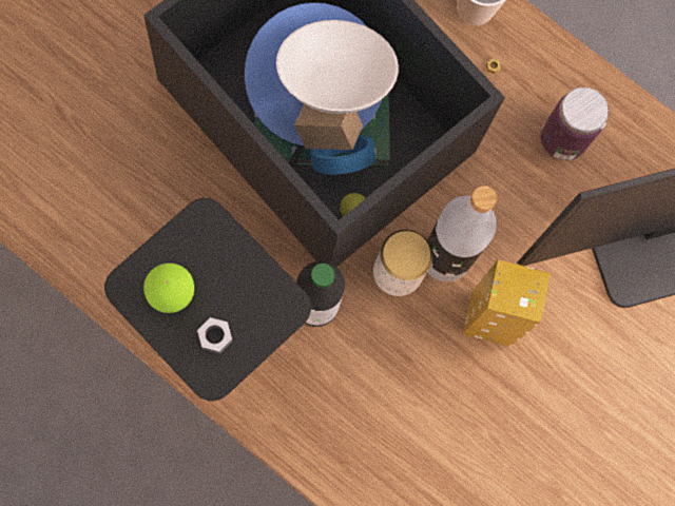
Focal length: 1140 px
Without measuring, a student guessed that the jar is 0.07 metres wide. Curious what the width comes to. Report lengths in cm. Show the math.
Distance from the camera ≈ 166.0 cm
Endpoints: (553, 109), (595, 137)
Size in the image = √((595 - 553)² + (137 - 109)²) = 50 px
Real size = distance from the camera · size in the image / focal length = 166.0 · 50 / 1140 = 7.3 cm
